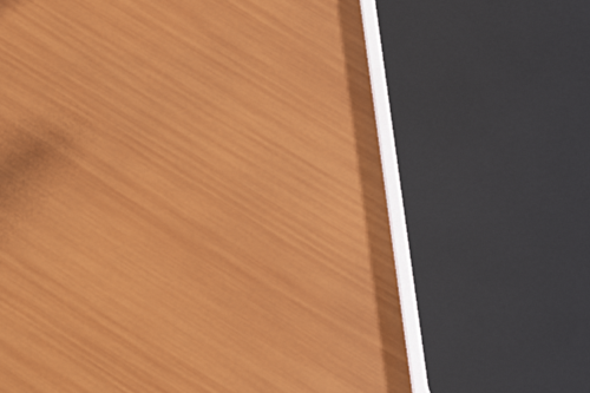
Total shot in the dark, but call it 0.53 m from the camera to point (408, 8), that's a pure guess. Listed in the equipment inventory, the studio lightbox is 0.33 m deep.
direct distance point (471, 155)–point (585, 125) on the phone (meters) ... 0.022
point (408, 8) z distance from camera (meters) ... 0.736
